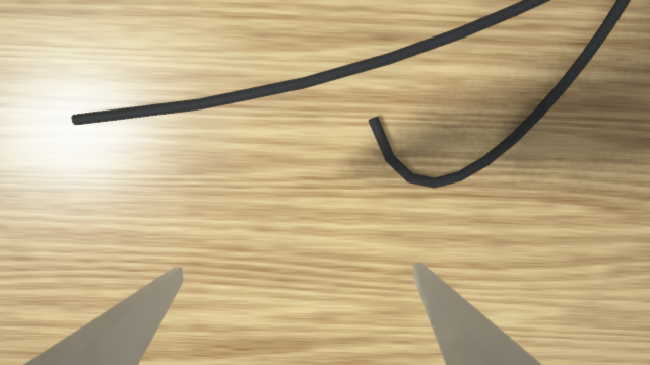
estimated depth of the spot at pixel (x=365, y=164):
9.9in
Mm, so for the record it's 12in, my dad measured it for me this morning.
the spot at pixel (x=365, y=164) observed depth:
12in
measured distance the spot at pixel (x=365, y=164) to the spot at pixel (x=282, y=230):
3.1in
